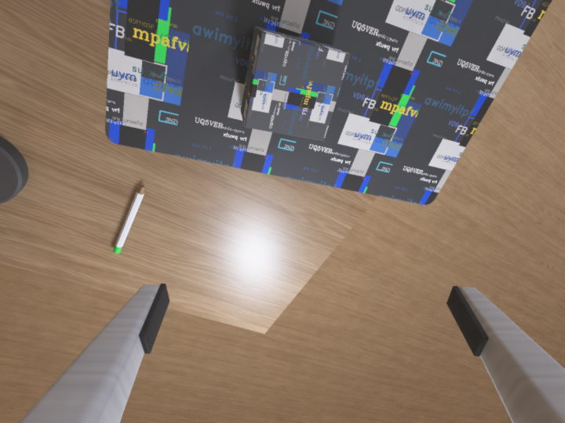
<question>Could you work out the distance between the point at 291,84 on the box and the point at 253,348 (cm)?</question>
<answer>166.4 cm.</answer>
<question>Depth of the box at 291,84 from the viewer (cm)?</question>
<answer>34.9 cm.</answer>
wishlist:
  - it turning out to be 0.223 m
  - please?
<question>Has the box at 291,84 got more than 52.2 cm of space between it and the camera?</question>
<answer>No.</answer>
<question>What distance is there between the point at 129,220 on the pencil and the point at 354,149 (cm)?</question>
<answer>32.2 cm.</answer>
